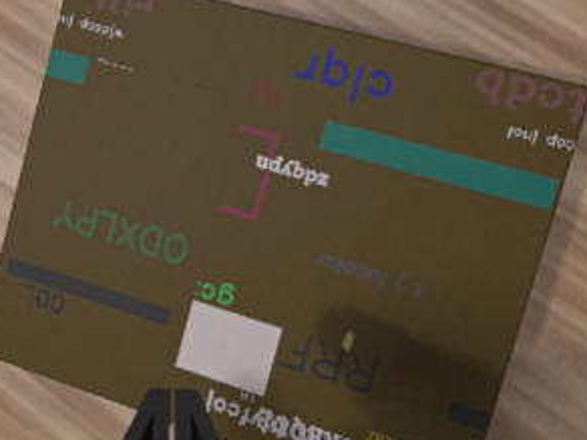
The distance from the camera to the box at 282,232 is 19.8 centimetres.
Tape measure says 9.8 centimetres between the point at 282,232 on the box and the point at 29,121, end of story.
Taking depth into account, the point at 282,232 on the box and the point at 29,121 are 9.8 centimetres apart.
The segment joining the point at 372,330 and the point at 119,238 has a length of 7.3 centimetres.
